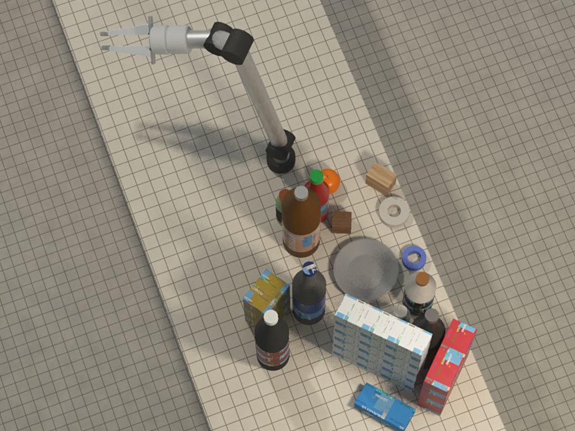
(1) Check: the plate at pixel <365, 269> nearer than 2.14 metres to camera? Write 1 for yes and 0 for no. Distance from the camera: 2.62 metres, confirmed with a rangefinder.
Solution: 0.
